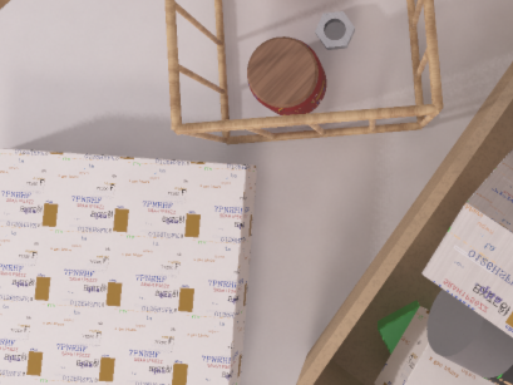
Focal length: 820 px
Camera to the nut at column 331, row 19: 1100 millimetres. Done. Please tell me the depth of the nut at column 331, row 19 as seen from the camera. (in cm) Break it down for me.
Distance from the camera ≈ 110.0 cm (given)
So the depth is 110.0 cm.
